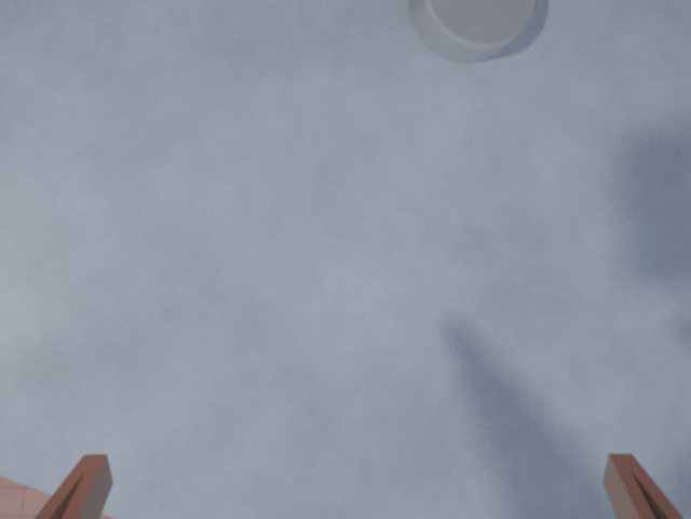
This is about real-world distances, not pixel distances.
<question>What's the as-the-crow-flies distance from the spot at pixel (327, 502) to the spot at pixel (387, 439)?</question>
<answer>1.2 inches</answer>
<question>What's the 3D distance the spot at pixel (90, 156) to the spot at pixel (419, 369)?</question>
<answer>5.6 inches</answer>
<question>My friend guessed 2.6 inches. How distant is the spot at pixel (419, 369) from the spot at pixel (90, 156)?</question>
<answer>5.6 inches</answer>
